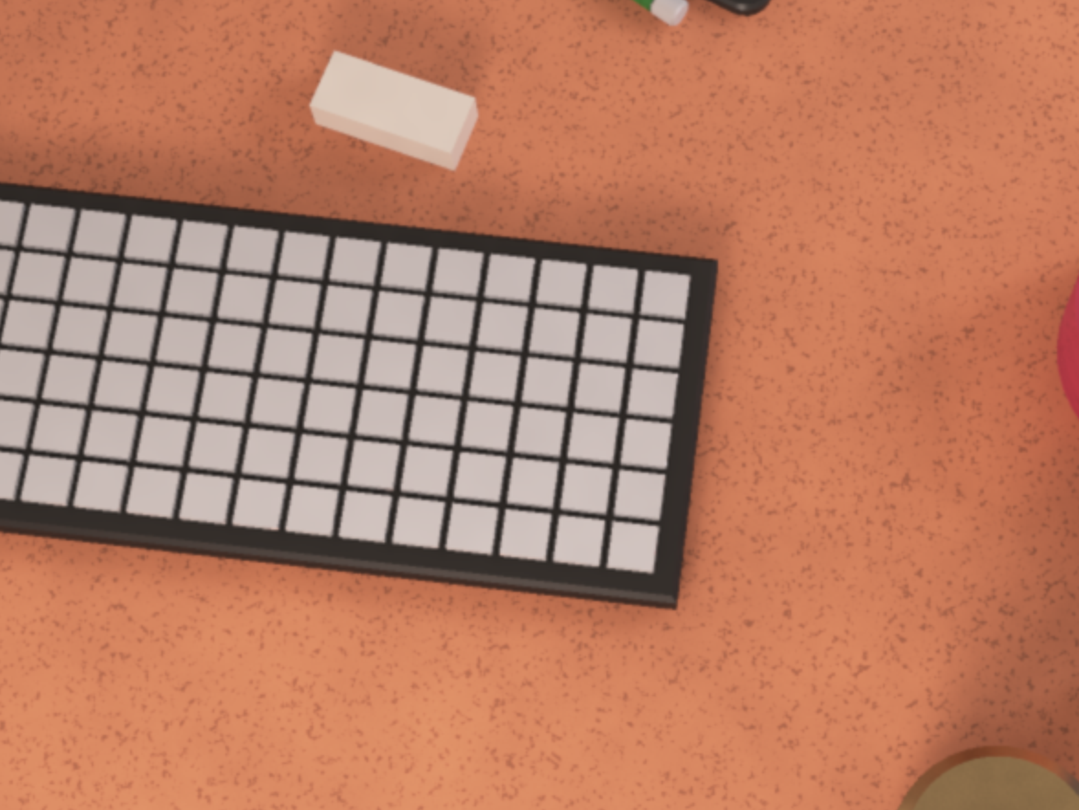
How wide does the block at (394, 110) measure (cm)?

Approximately 2.7 centimetres

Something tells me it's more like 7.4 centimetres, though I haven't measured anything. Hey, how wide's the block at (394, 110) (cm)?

Approximately 2.7 centimetres

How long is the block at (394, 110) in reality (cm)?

Approximately 5.9 centimetres

